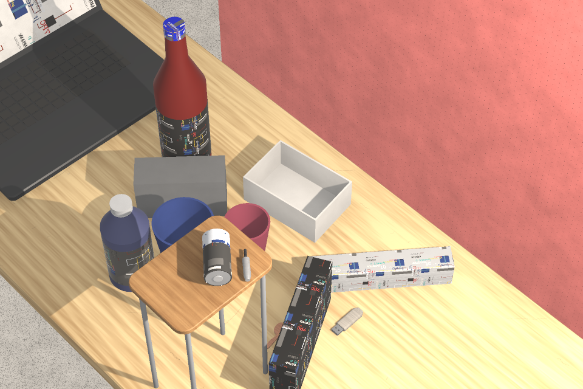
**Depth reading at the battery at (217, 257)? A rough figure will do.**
Along the camera's viewing axis, the battery at (217, 257) is 1.5 meters out.

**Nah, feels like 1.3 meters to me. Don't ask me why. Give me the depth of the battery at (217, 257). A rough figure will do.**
The camera is separated from the battery at (217, 257) by 1.5 meters.

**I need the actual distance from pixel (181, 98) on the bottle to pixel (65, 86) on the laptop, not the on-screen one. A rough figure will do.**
In the real scene, pixel (181, 98) on the bottle and pixel (65, 86) on the laptop are separated by 0.3 meters, point to point.

